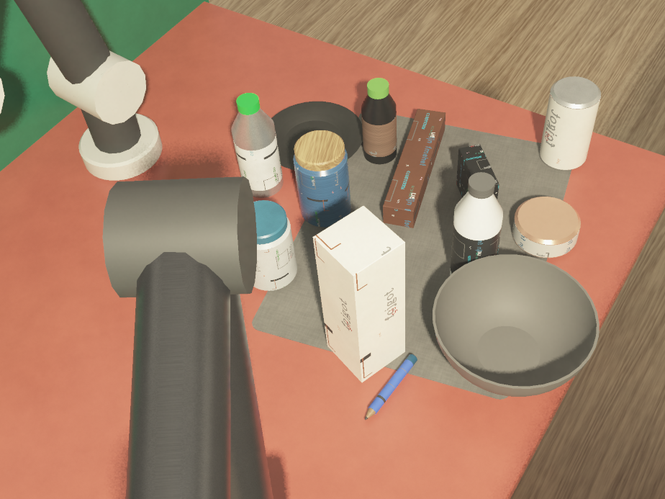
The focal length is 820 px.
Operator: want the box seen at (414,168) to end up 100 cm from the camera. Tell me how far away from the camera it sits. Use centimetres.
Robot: ~115 cm
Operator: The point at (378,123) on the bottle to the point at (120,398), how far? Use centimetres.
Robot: ~50.9 cm
